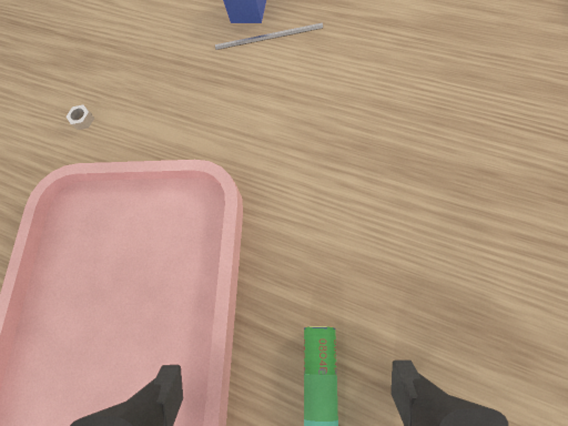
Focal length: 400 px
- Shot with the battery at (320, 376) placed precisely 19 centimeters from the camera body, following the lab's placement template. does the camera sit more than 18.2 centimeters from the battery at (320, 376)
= Yep
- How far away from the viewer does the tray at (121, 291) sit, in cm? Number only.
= 23.3
